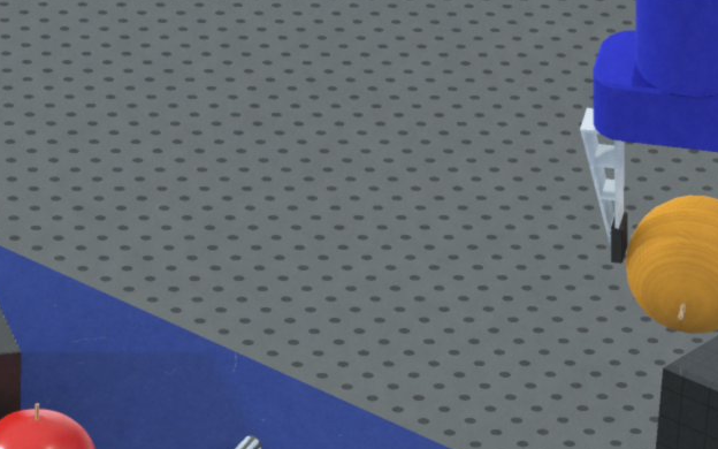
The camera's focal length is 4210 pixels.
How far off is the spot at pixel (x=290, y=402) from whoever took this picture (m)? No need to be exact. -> Around 2.6 m
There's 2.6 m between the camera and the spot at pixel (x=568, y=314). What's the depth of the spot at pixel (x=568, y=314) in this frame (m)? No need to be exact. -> 2.6 m
